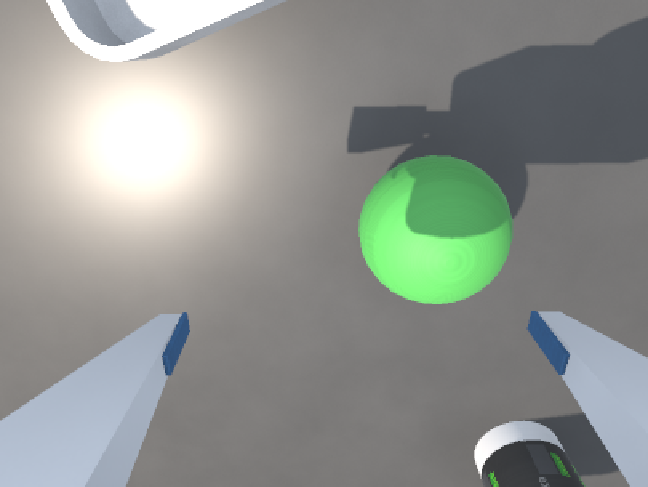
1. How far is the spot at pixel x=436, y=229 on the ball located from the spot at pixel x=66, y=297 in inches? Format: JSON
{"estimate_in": 8.6}
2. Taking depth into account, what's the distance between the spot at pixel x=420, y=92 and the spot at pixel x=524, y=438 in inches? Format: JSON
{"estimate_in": 8.6}
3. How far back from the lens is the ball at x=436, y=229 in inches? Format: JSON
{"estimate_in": 6.8}
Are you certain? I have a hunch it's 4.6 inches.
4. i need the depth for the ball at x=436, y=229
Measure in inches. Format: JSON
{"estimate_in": 6.8}
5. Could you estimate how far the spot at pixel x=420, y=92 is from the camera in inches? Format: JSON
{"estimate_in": 8.4}
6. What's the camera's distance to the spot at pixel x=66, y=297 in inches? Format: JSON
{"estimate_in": 10.3}
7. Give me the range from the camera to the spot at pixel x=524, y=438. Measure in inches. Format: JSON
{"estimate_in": 11.2}
